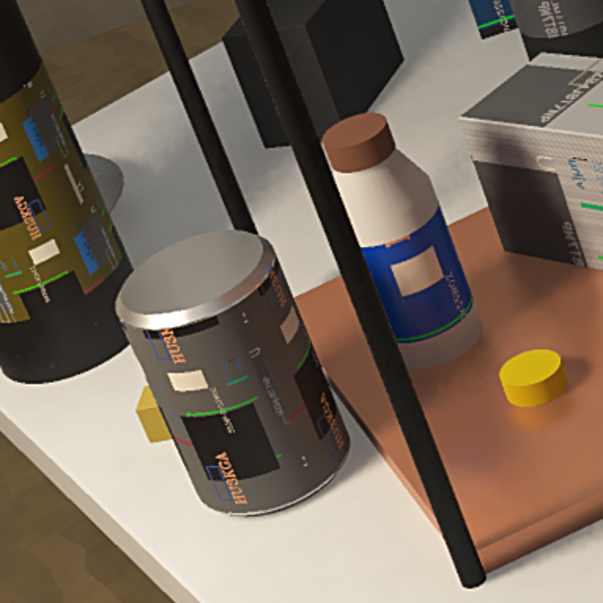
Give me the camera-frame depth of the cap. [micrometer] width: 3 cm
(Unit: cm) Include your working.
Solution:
True span ≈ 3.0 cm (given)
Edges: (505, 387), (563, 368)
Apparent span = sqrt((563 - 505)^2 + (387 - 368)^2) = 61 px
Focal length ≈ 2170 px
Distance from the camera = focal length * true span / apparent span = 2170 * 3.0 / 61 = 106.7 cm
